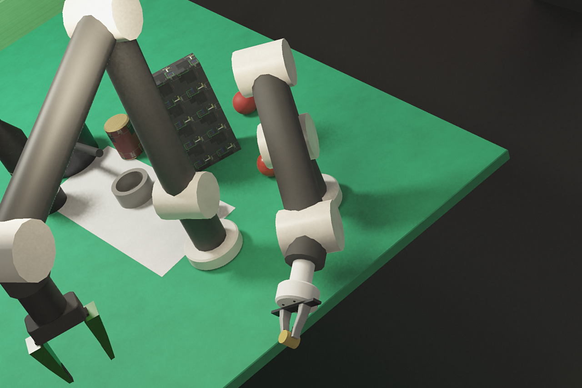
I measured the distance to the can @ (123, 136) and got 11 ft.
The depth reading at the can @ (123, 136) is 11 ft.
